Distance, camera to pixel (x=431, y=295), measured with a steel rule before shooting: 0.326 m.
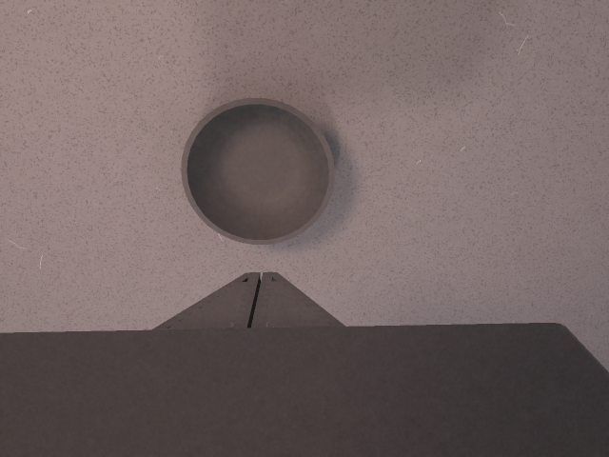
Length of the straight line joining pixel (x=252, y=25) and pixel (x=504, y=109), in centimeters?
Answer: 16.2
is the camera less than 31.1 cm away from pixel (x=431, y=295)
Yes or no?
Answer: No.
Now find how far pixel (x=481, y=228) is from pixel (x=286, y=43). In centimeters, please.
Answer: 18.2
